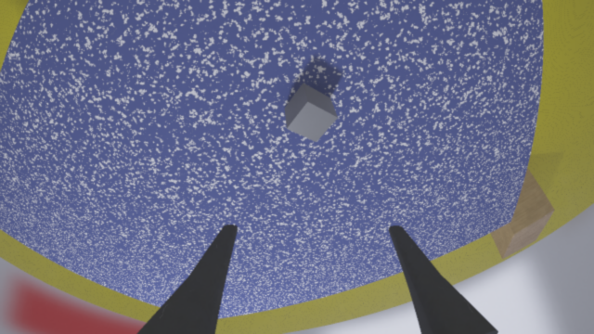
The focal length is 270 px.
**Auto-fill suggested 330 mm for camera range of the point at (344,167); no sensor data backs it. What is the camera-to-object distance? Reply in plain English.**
In camera coordinates, the point at (344,167) has a depth of 279 mm.

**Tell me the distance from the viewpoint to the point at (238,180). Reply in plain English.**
The camera is separated from the point at (238,180) by 277 mm.

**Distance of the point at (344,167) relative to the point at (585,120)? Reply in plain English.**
The vector from the point at (585,120) to the point at (344,167) has a length of 2219 mm.

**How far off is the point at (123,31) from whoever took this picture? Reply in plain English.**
The point at (123,31) has a depth from the camera of 150 mm.

